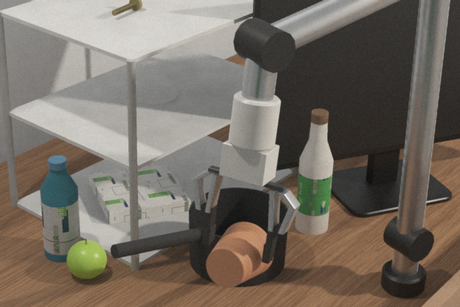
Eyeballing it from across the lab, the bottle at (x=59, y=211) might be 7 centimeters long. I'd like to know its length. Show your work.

Depth ≈ 167.2 cm
Opposite edges: (57, 155), (63, 262)
Apparent size = √((63 - 57)² + (262 - 155)²) = 107 px
Focal length ≈ 1000 px
Actual size = depth × apparent size / focal length = 167.2 × 107 / 1000 = 17.9 cm
